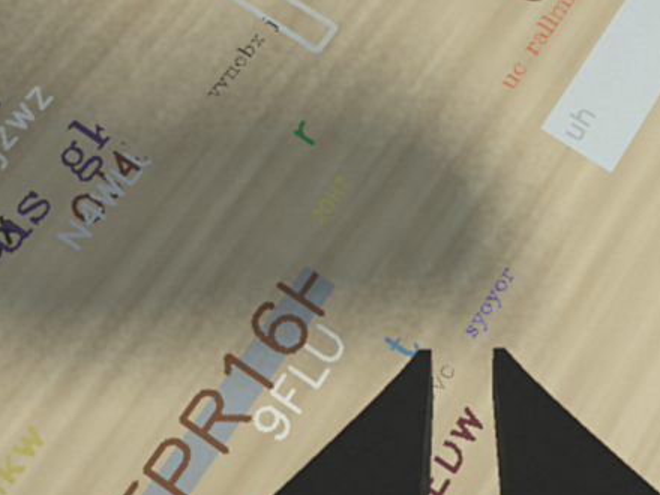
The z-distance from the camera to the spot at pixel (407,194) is 134mm.
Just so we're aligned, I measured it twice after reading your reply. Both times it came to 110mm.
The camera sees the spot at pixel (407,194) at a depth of 110mm.
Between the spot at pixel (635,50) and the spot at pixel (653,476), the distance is 88mm.
